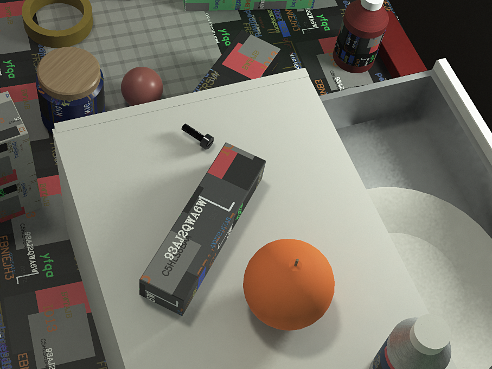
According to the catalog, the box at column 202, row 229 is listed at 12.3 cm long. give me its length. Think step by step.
True span = 12.3 cm (given)
So the length is 12.3 cm.
